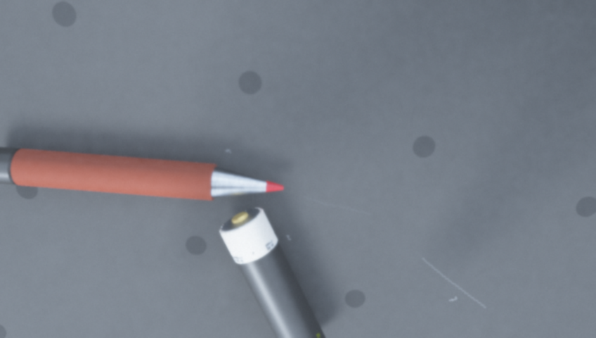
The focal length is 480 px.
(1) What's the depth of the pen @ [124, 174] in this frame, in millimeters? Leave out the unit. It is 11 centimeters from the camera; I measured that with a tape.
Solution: 110
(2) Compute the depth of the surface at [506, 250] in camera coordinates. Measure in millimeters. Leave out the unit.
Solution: 123
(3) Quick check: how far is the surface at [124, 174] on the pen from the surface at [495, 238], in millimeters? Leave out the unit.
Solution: 93
